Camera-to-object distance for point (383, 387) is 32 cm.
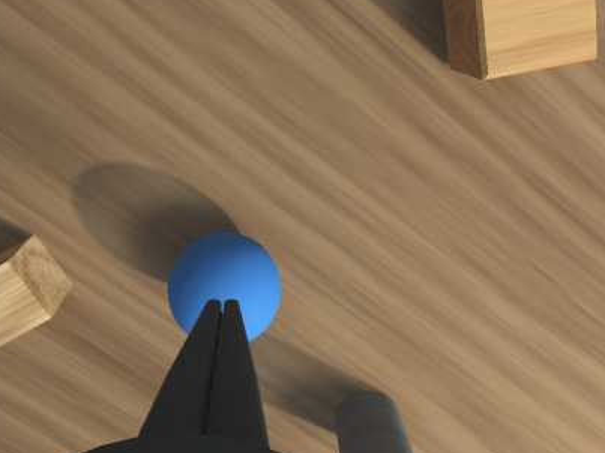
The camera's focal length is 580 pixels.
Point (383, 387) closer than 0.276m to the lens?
no
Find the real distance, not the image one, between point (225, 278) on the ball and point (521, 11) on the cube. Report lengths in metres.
0.152m
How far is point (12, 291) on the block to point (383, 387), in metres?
0.191m
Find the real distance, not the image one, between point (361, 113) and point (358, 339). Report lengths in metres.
0.118m
